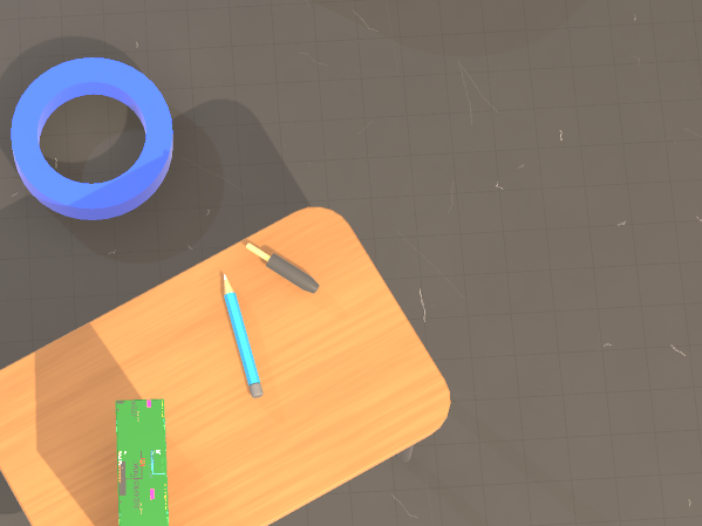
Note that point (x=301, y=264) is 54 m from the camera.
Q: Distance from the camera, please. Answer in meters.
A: I think there's been a mix-up: it looks like 1.93 m, not 54 m.
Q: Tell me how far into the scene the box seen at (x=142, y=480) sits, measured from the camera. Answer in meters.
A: 1.79 m.
